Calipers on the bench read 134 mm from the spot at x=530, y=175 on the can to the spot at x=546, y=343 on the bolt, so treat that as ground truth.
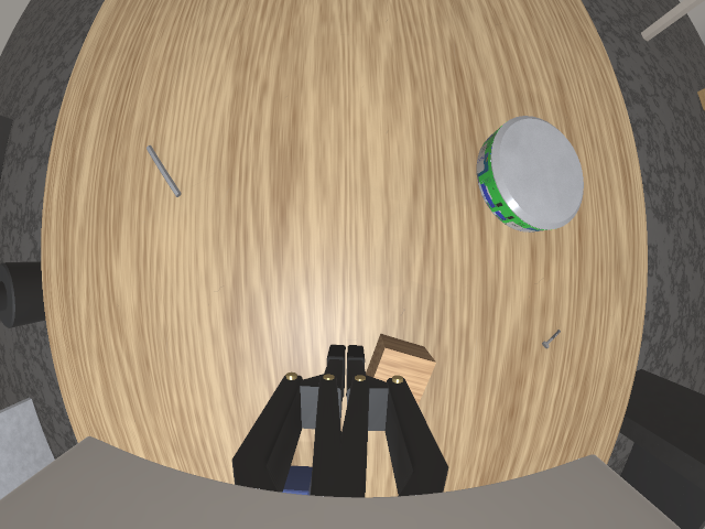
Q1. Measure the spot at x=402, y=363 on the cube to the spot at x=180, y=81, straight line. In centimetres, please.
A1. 29.8 cm

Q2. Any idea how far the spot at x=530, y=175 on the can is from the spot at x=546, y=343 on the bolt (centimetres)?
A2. 13.4 cm

